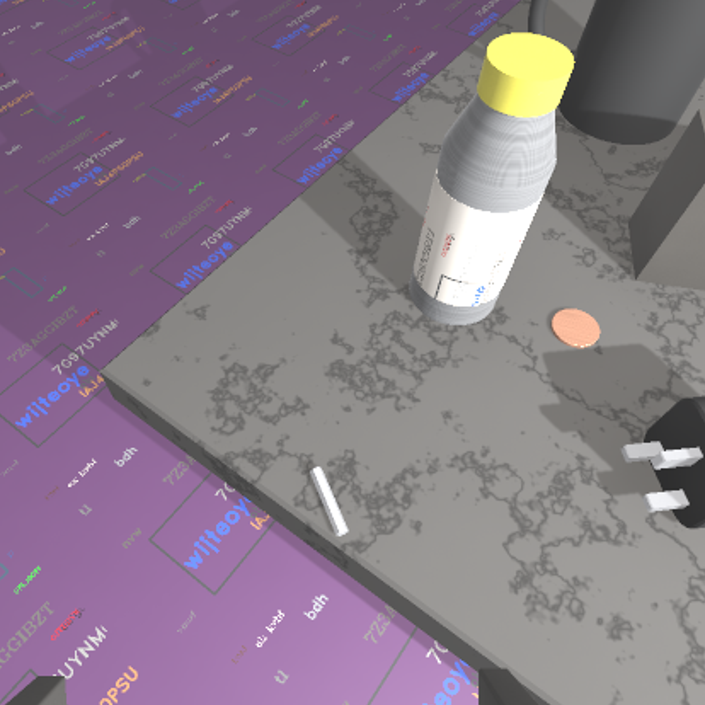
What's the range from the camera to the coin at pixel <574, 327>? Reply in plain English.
Maybe 0.304 m.
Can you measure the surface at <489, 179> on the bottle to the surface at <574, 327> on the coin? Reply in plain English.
Roughly 0.107 m in a straight line.
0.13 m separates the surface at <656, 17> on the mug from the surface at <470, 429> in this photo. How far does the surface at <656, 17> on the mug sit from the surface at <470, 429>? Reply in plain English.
From what you told me, 0.13 m.
